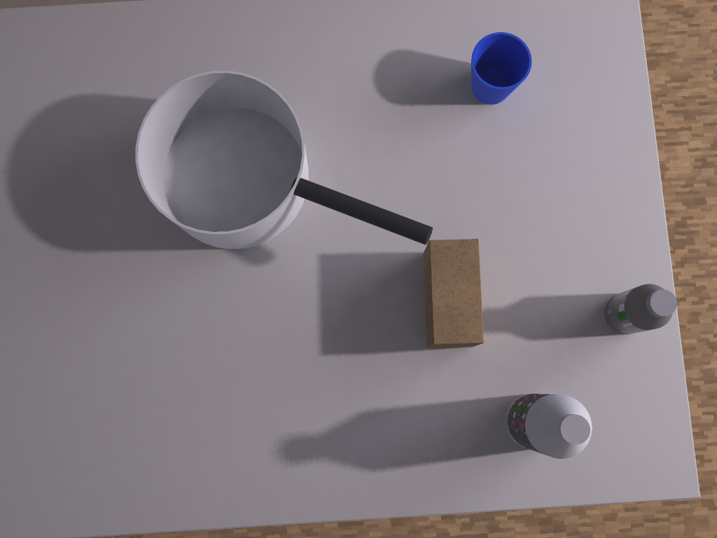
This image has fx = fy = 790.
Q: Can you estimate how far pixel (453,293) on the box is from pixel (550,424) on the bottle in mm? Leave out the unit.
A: 189
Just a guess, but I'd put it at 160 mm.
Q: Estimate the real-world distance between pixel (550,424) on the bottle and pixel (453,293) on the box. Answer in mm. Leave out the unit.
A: 189
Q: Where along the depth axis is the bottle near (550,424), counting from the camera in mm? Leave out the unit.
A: 826
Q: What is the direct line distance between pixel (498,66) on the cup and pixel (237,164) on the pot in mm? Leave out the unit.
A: 371
